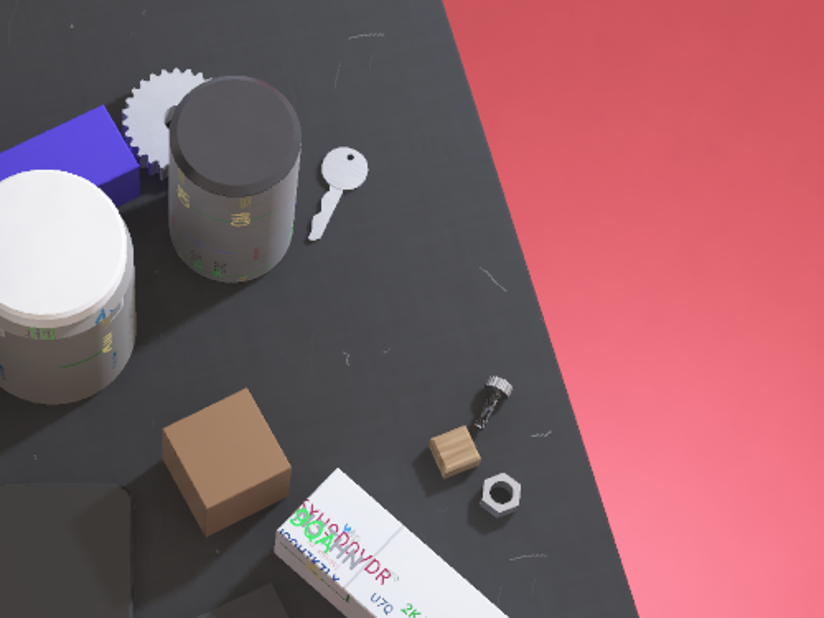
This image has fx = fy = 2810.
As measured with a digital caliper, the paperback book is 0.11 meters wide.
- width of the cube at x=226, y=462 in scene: 0.06 meters
